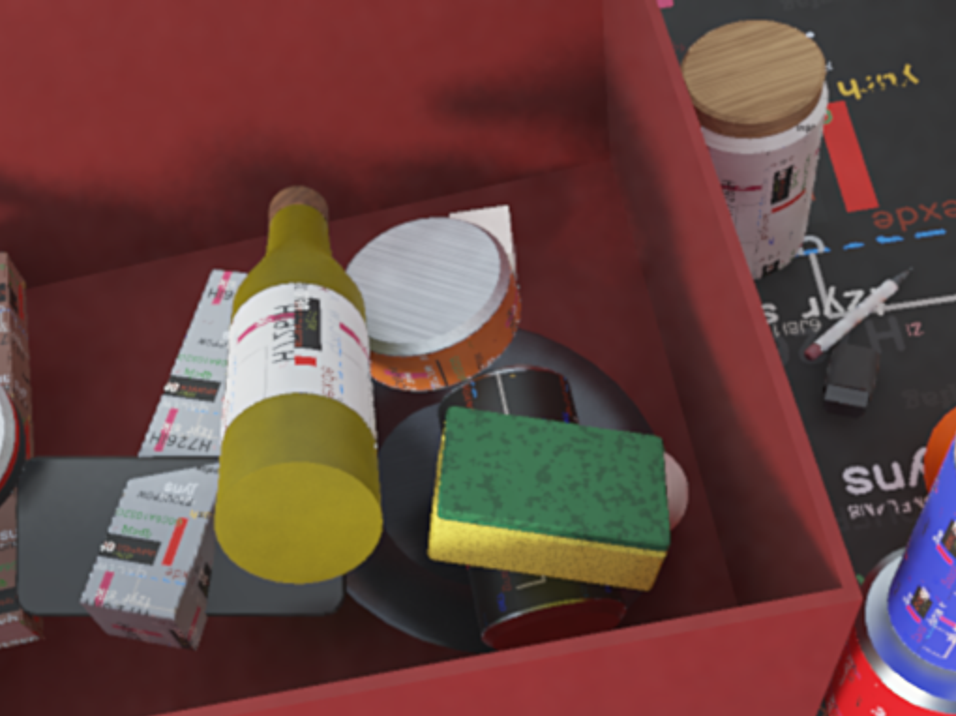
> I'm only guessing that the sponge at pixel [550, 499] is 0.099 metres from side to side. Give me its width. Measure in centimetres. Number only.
6.3
